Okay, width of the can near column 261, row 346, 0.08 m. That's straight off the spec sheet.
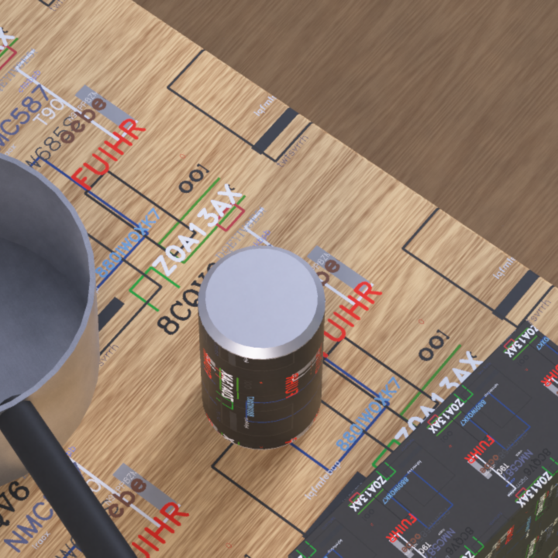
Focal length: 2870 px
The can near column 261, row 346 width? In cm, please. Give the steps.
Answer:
True span = 8.0 cm, as given
There's nothing to calculate: the width is 8.0 cm.
